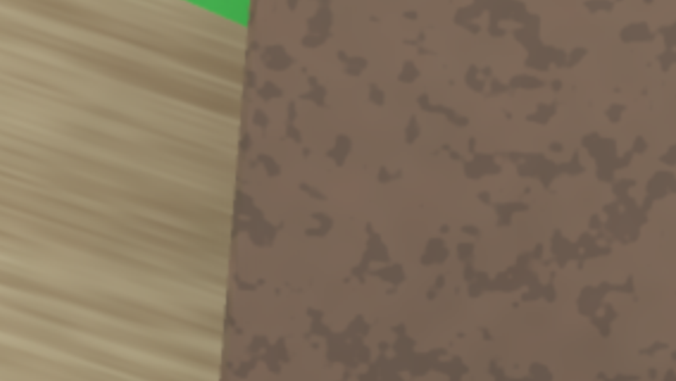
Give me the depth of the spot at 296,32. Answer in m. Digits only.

0.13

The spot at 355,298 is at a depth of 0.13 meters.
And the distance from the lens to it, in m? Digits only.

0.13

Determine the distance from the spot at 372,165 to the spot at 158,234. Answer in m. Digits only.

0.06

